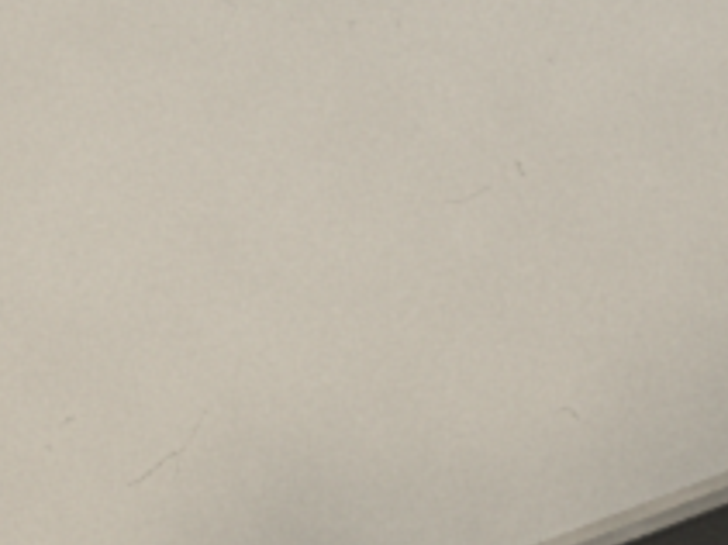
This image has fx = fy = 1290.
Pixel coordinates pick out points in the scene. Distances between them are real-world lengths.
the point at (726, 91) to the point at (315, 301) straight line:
85 mm
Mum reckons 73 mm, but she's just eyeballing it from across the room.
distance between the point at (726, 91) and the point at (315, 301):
85 mm
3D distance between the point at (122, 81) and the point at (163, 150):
17 mm
